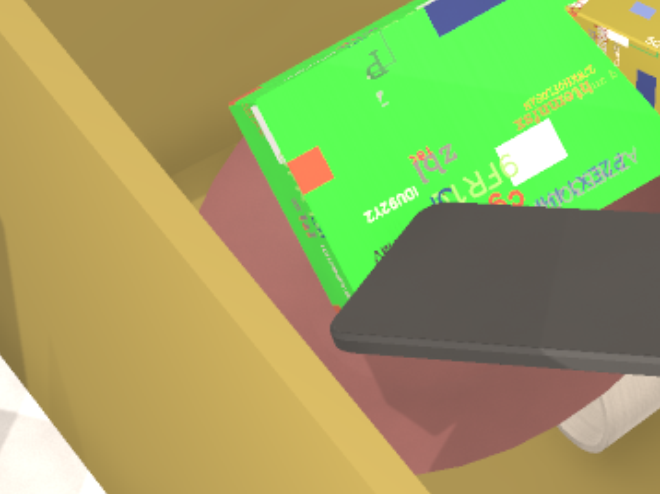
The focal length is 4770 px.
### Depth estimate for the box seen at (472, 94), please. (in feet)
5.4

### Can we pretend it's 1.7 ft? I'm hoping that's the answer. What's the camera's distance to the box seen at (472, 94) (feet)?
5.4

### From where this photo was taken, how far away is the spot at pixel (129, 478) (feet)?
5.6

